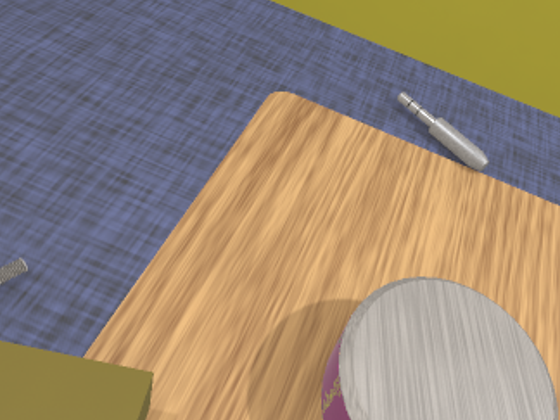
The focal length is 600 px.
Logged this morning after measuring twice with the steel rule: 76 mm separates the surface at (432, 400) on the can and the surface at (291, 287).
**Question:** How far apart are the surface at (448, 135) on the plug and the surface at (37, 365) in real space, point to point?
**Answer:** around 220 mm

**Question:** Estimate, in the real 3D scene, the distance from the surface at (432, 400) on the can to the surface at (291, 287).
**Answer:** 76 mm

